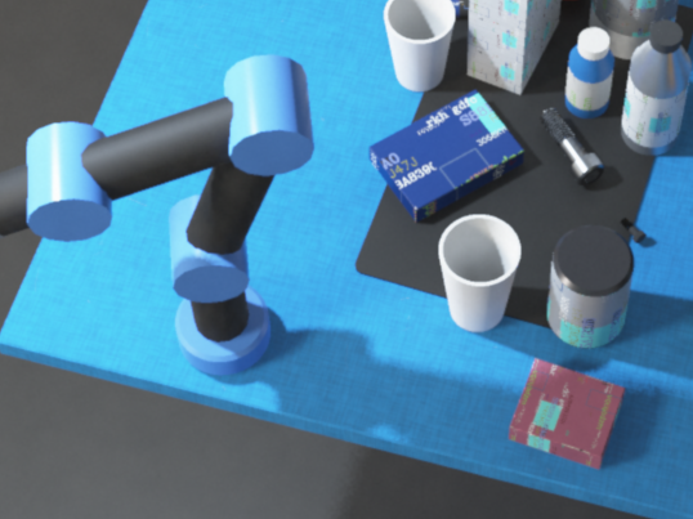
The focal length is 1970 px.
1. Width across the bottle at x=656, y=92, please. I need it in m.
0.06
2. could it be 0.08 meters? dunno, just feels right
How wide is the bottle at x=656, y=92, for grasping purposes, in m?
0.06
